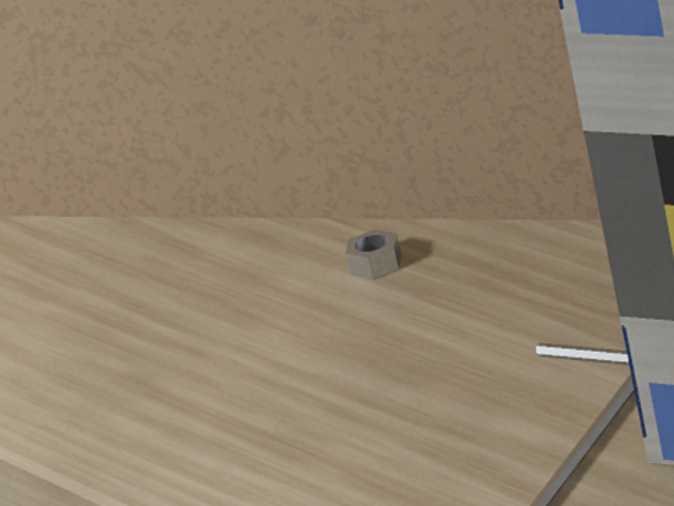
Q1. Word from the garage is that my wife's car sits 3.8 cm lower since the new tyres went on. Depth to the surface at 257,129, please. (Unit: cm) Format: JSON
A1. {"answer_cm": 93.4}

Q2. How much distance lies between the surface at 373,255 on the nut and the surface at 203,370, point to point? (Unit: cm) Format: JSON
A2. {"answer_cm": 5.5}

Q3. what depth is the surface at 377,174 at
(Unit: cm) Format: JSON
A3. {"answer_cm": 92.7}

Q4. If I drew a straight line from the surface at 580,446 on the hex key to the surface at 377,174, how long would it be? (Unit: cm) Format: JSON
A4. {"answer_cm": 14.2}

